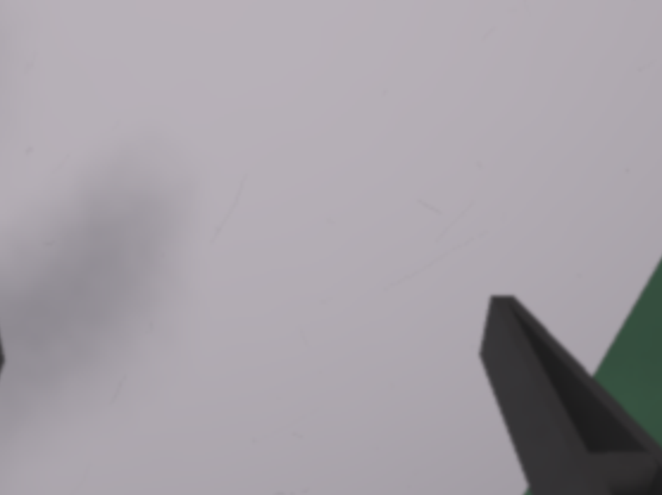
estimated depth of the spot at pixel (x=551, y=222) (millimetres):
334
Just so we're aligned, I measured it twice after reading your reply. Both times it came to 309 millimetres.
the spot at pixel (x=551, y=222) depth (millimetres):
309
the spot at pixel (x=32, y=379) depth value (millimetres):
261
